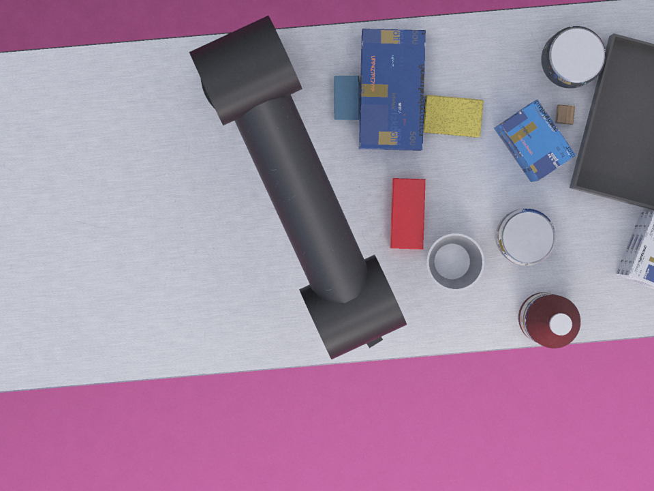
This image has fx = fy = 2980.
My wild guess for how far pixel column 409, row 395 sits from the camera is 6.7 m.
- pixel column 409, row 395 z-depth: 5.1 m
